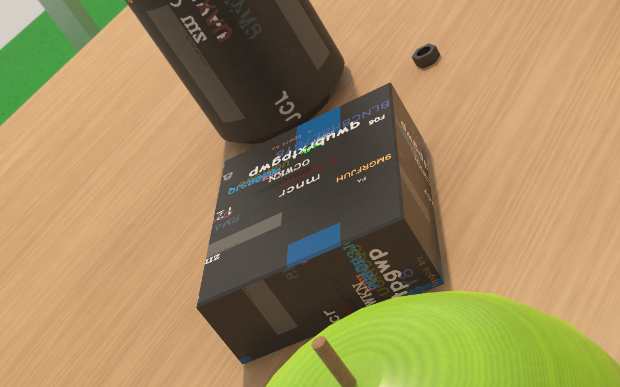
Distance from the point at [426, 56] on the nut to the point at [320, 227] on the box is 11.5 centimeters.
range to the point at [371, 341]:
13.6 centimeters.
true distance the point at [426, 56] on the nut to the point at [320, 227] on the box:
11.5 centimeters.
